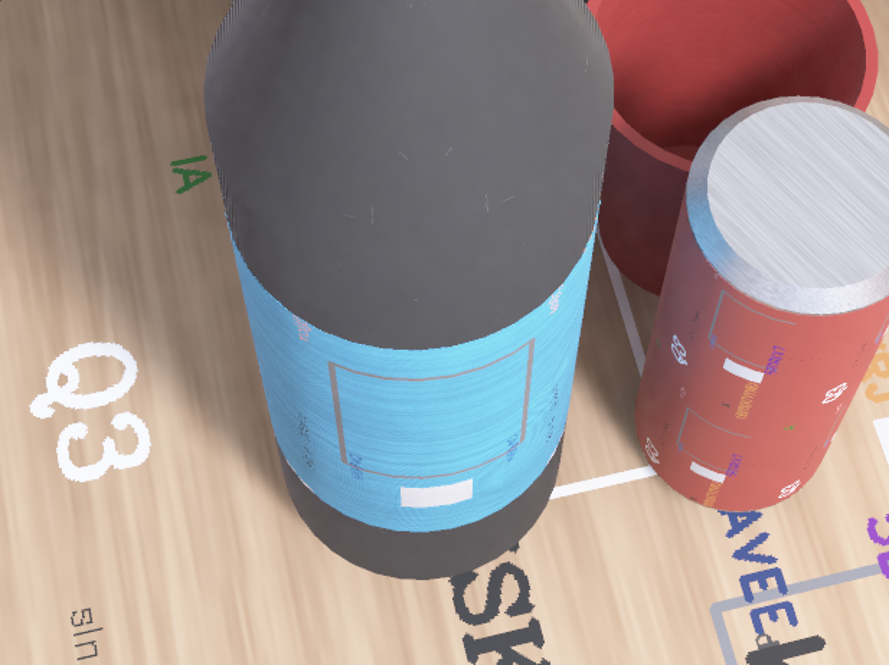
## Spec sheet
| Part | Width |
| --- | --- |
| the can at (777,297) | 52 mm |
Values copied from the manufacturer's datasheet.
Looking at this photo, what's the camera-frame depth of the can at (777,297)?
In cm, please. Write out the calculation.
True size = 5.2 cm (as stated)
Edge pixels: (670, 253), (874, 355)
Size in the image = √((874 - 670)² + (355 - 253)²) = 228 px
Focal length ≈ 1920 px
Distance from the camera = focal length × true size / size in the image = 1920 × 5.2 / 228 = 43.8 cm
